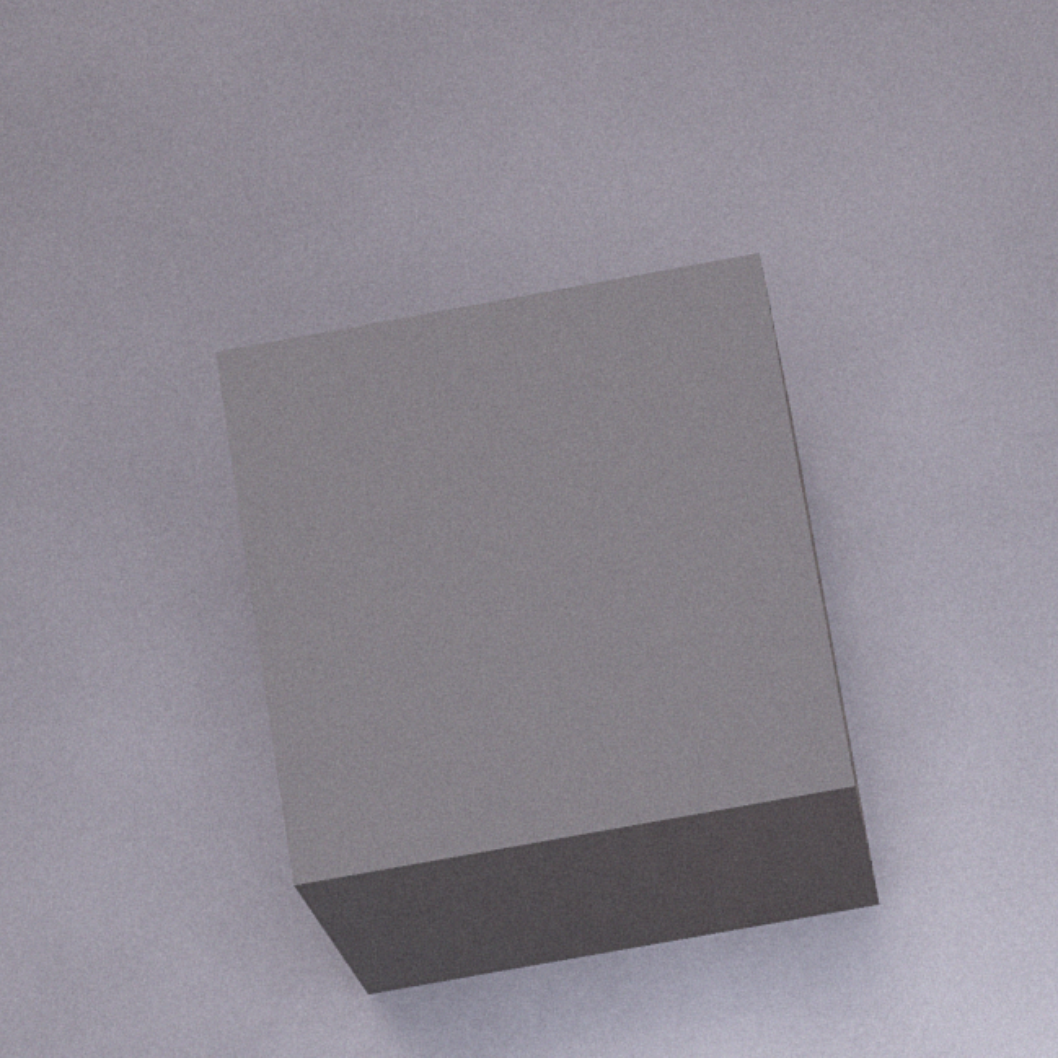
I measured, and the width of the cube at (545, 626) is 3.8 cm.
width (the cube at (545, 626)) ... 3.8 cm
